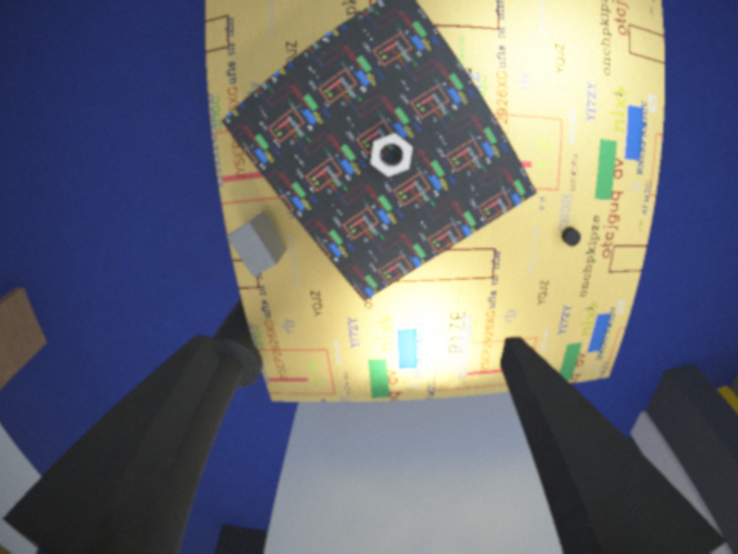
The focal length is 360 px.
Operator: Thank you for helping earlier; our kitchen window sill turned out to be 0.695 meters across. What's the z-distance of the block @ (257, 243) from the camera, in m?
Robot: 0.369 meters
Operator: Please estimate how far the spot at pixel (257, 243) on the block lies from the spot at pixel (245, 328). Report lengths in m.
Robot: 0.181 meters
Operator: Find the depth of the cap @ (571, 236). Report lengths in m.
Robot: 0.386 meters
